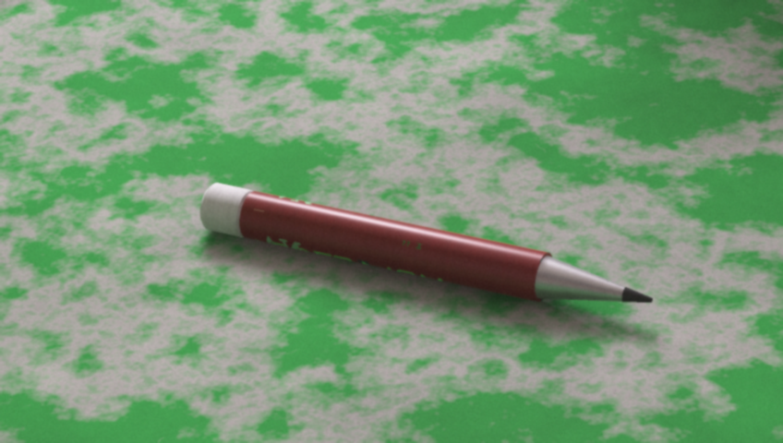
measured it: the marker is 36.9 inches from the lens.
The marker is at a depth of 36.9 inches.
